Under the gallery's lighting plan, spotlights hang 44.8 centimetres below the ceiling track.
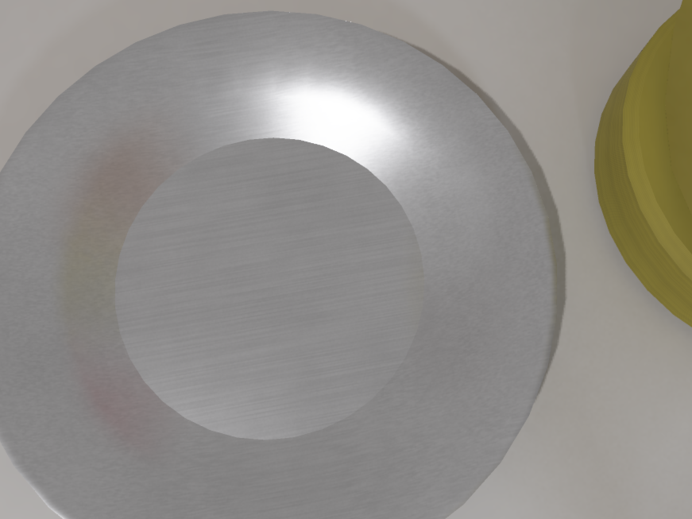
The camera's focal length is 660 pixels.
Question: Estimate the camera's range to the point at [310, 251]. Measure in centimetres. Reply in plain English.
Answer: About 24.5 centimetres from the camera.

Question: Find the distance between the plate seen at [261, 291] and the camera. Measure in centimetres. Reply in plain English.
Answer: Somewhere near 24.1 centimetres.

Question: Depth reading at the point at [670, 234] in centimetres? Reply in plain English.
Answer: I'd estimate 21.6 centimetres.

